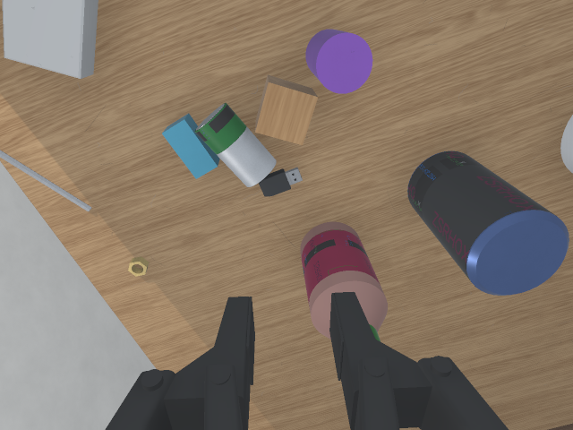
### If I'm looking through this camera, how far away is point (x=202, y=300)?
about 39.9cm

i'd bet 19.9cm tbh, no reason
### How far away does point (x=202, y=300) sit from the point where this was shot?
about 39.9cm

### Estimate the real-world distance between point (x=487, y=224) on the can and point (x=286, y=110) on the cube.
about 15.4cm

